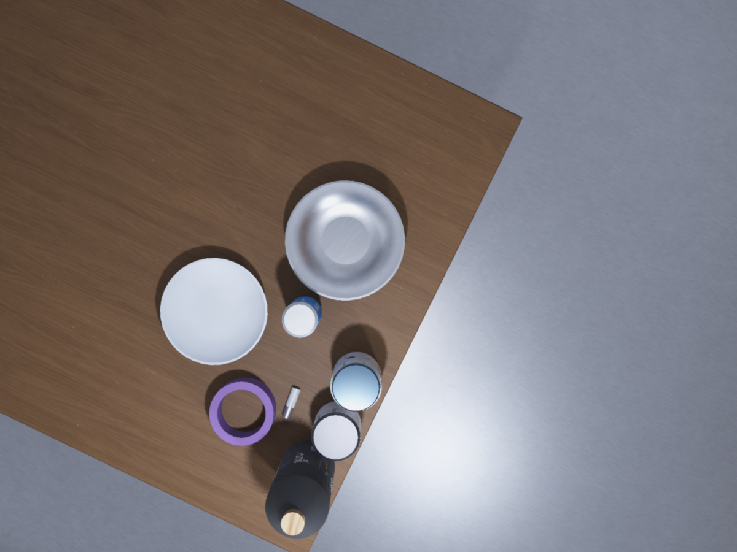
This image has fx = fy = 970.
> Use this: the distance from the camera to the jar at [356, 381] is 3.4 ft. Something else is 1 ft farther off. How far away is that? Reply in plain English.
That would be 4.4 ft.
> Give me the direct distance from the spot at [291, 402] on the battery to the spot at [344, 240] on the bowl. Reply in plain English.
Straight line: 0.6 ft.
